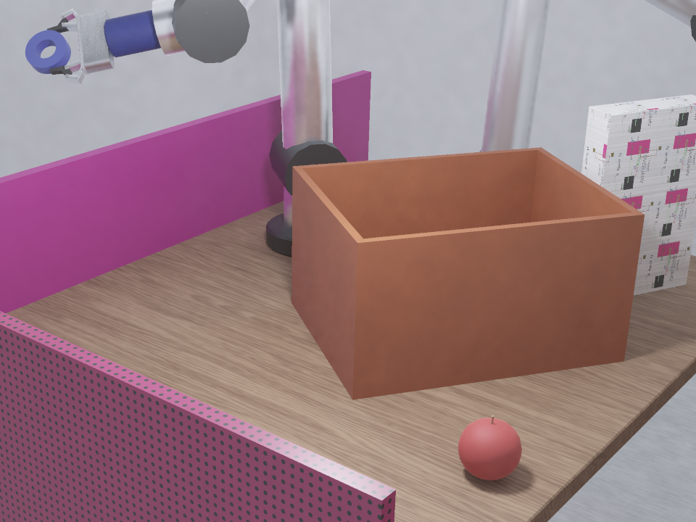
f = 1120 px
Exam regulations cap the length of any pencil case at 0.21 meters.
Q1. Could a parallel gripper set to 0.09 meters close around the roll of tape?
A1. yep

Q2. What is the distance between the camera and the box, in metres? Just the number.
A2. 1.7

